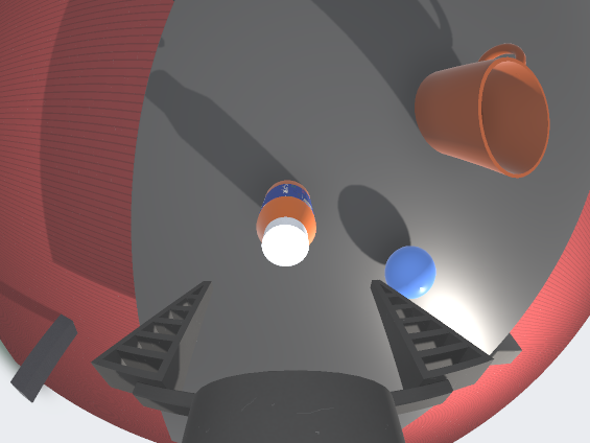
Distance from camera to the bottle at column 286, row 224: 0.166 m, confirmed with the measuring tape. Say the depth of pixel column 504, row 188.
0.254 m

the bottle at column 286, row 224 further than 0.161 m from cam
yep

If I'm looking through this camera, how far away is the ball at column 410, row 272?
0.236 m

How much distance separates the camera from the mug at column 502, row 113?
0.181 m

